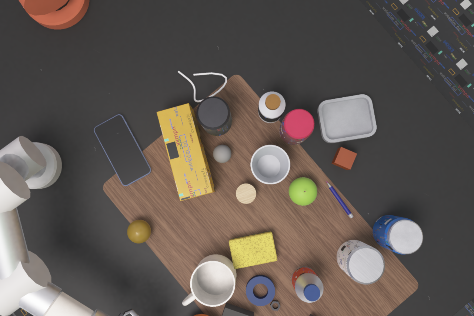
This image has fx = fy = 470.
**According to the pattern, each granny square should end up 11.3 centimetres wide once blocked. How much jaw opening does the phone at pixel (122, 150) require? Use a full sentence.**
Edge to edge, the phone at pixel (122, 150) spans 7.2 centimetres.

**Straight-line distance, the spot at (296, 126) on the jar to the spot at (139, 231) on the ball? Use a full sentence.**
The vector from the spot at (296, 126) on the jar to the spot at (139, 231) on the ball has a length of 39 centimetres.

